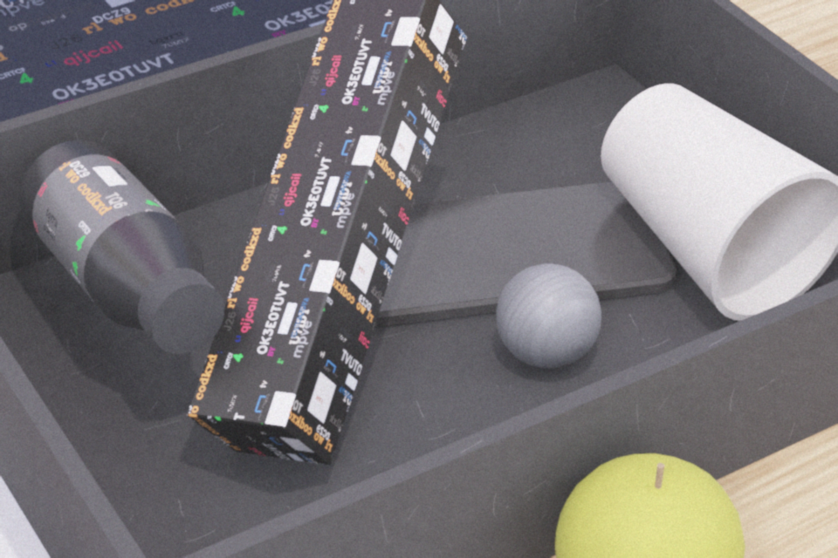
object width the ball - 4.2 cm.
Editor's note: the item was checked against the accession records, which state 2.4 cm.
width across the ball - 2.4 cm.
